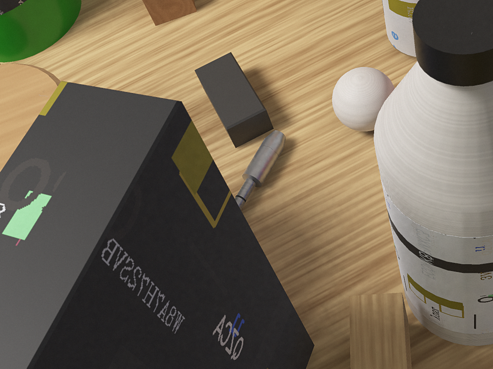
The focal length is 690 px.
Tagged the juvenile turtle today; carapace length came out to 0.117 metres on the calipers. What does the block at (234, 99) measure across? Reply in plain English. That'd be about 0.025 metres.
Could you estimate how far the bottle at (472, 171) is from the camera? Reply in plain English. The bottle at (472, 171) sits about 0.211 metres away.
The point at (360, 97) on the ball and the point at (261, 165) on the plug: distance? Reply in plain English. Roughly 0.066 metres in a straight line.
